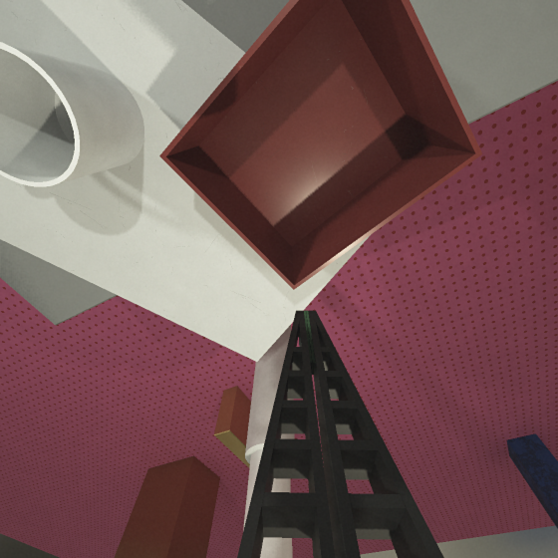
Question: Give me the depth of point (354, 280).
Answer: Approx. 1.382 metres

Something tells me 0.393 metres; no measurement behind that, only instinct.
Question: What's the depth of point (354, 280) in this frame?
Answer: Approx. 1.382 metres

